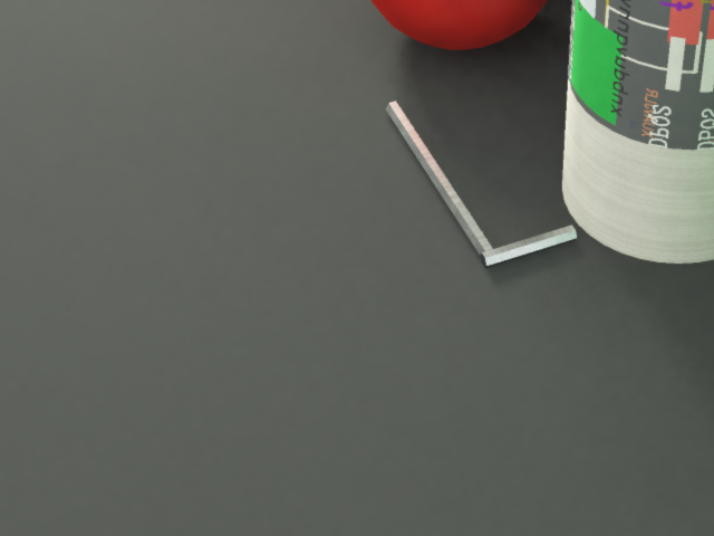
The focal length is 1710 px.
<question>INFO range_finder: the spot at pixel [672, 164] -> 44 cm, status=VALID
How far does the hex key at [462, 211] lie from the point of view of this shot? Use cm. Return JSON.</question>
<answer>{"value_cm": 47.7}</answer>
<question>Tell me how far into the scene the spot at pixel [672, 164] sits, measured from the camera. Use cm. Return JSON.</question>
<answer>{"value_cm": 44}</answer>
